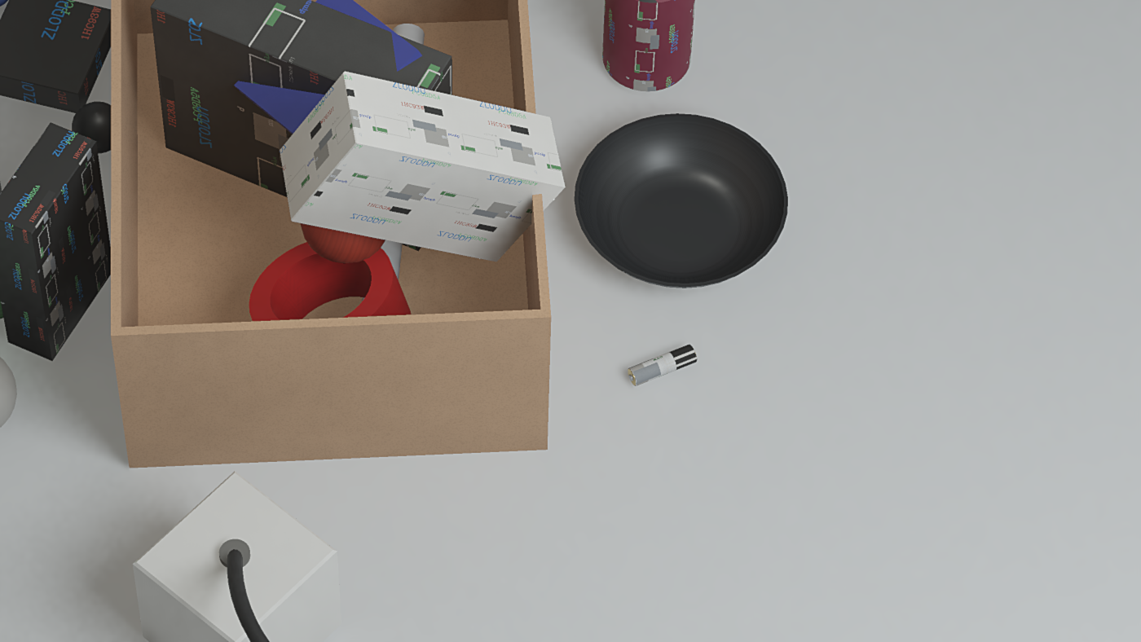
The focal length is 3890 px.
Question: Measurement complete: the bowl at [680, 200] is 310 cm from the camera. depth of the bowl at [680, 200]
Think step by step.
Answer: Distance = 310.0 cm (given)
So the depth is 310.0 cm.
